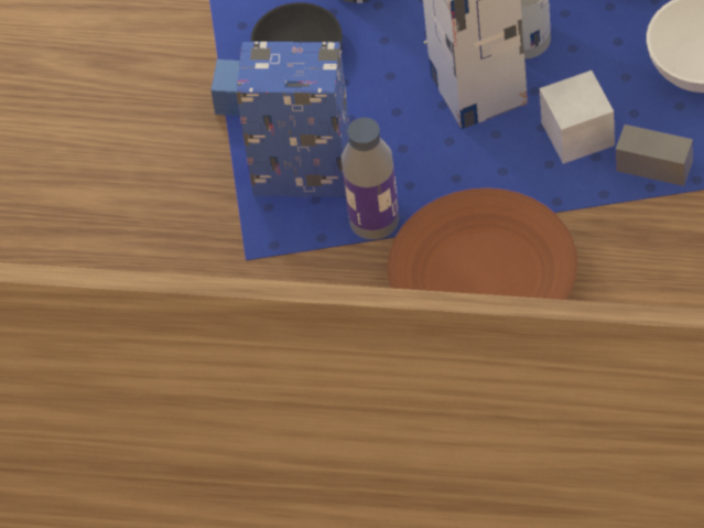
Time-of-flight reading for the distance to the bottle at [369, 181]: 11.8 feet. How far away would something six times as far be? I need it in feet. 70.8
